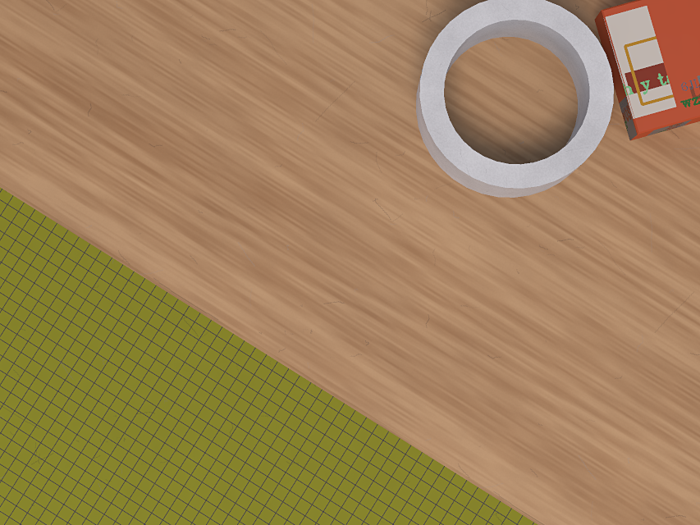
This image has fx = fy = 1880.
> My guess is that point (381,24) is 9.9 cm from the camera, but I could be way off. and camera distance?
Roughly 102.8 cm.
